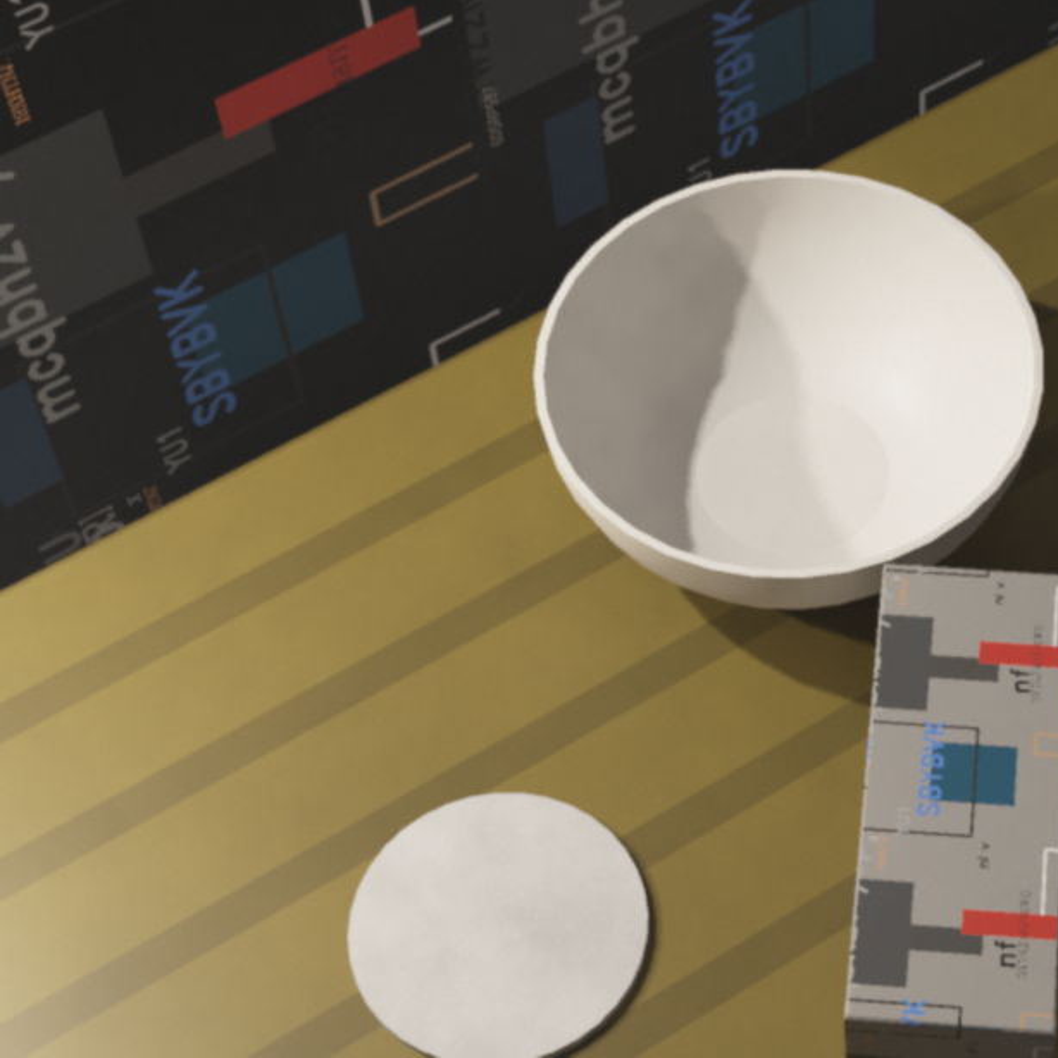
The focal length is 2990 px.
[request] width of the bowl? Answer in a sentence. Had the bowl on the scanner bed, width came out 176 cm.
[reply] That 176 cm doesn't fit this picture. I'd estimate 176mm.
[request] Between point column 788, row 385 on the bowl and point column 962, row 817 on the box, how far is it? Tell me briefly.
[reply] Somewhere around 246mm.
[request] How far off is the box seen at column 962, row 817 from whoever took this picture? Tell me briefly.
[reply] Roughly 917mm from the viewpoint.
